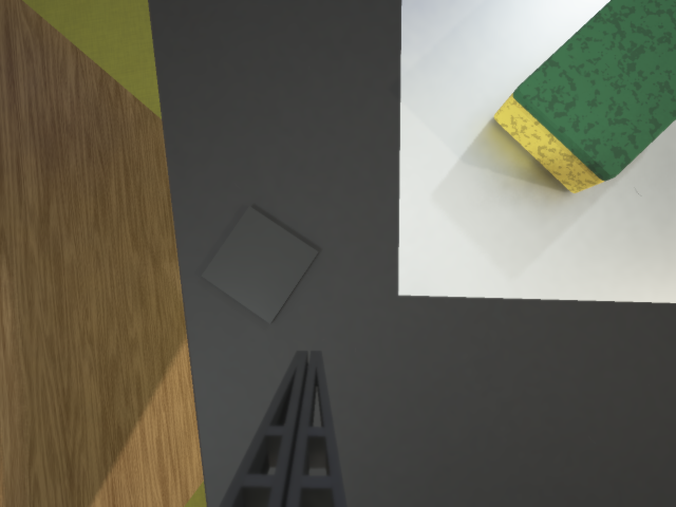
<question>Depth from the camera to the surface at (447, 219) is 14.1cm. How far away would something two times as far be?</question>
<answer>28.2cm</answer>
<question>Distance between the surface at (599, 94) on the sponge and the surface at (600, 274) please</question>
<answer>6.9cm</answer>
